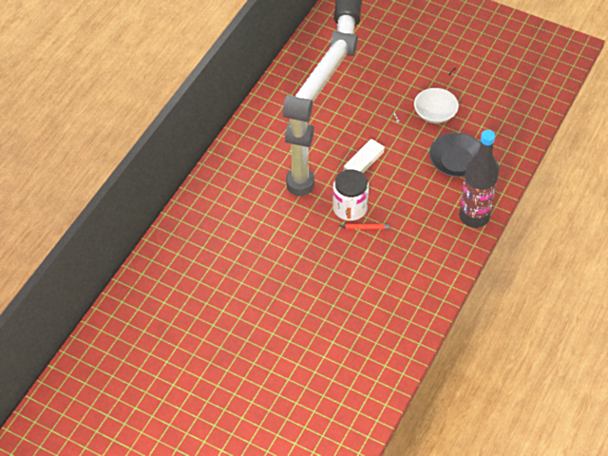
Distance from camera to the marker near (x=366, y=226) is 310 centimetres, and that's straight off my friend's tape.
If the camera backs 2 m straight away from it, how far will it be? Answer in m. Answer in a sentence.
That comes to 5.1 m.
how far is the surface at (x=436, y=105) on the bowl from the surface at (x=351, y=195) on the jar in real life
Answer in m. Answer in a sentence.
The straight-line distance between the surface at (x=351, y=195) on the jar and the surface at (x=436, y=105) on the bowl is 0.44 m.
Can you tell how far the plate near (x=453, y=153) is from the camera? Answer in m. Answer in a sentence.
The depth at the plate near (x=453, y=153) is 3.24 m.
